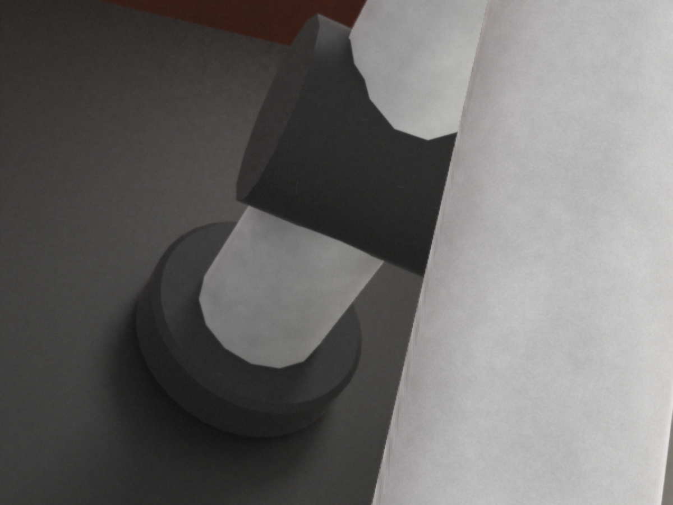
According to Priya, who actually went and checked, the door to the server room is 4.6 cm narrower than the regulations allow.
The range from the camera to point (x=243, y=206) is 89 cm.
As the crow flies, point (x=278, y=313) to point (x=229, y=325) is 4 cm.
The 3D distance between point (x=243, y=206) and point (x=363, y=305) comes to 10 cm.
